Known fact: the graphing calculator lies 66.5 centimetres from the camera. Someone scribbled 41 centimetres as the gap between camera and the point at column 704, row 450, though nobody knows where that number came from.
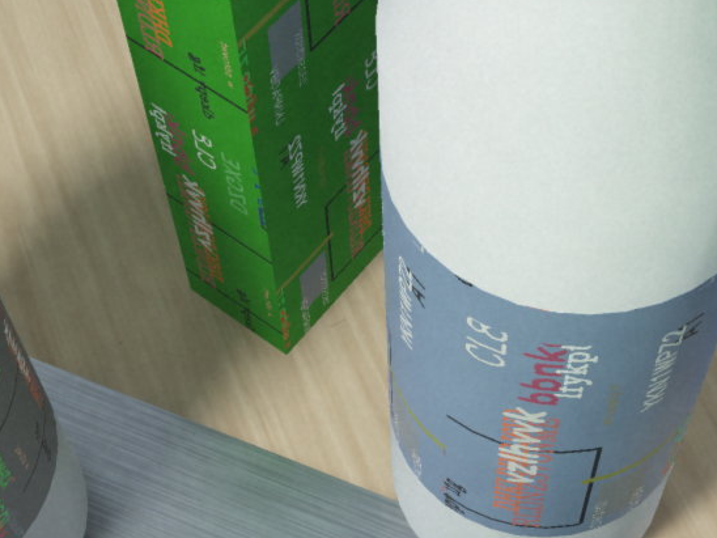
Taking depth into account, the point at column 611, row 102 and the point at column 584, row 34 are 1.2 centimetres apart.
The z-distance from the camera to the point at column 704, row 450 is 41.8 centimetres.
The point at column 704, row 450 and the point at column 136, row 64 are 19 centimetres apart.
